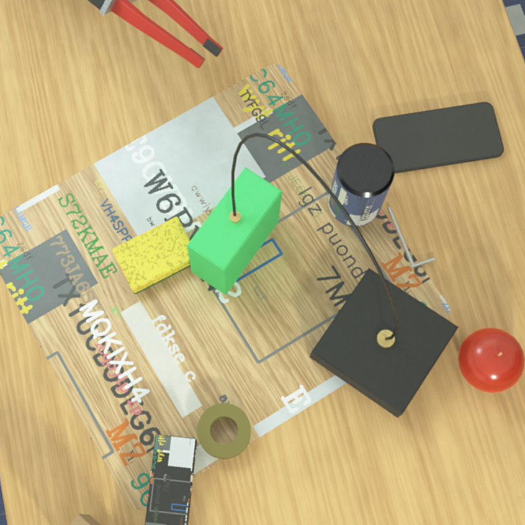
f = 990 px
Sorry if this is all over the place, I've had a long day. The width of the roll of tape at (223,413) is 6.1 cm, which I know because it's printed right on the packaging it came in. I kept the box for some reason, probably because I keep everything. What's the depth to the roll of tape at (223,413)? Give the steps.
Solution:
Physical size ≈ 6.1 cm (as stated)
Opposite edges: (197, 430), (251, 430)
Size in the image = 251 - 197 = 54 px
Distance from the camera = focal length × physical size / size in the image = 990 × 6.1 / 54 = 111.8 cm
